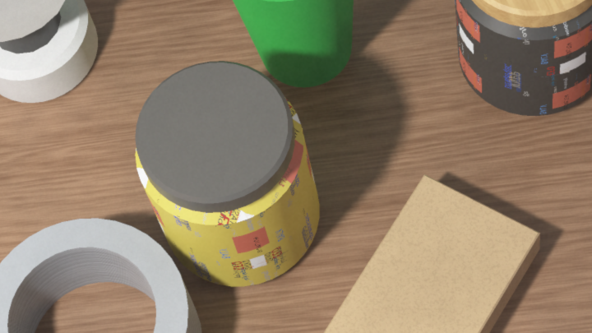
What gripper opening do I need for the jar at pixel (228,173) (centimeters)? 8
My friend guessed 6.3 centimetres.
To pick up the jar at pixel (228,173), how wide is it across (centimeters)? 8
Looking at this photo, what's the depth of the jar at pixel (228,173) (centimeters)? 82.5
